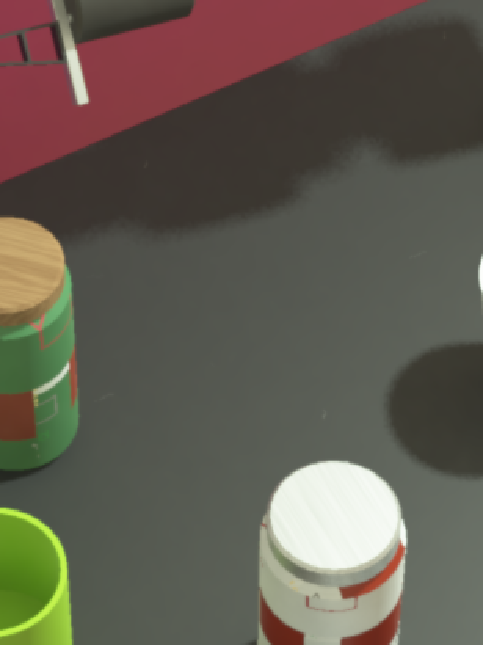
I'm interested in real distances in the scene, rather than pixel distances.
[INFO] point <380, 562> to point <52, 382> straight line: 0.23 m
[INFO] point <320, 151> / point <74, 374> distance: 0.24 m
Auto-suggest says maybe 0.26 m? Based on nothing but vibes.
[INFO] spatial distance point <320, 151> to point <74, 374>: 0.24 m
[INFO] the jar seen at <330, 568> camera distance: 1.6 m
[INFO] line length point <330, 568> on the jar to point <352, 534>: 0.02 m
